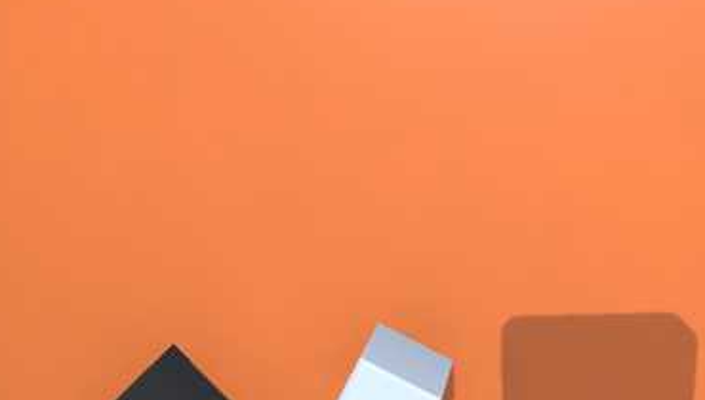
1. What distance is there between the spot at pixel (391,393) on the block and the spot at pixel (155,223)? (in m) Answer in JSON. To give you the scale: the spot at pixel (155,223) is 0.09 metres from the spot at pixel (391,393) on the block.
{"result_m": 0.09}
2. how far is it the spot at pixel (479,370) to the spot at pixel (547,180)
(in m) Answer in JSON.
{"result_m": 0.061}
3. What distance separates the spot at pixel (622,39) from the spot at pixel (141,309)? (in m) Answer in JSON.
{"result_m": 0.168}
